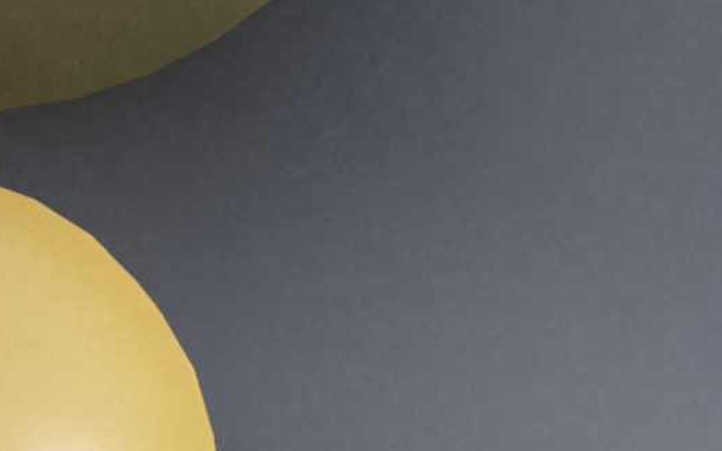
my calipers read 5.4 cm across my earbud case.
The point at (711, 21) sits 40.1 cm from the camera.
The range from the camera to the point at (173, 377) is 32.8 cm.
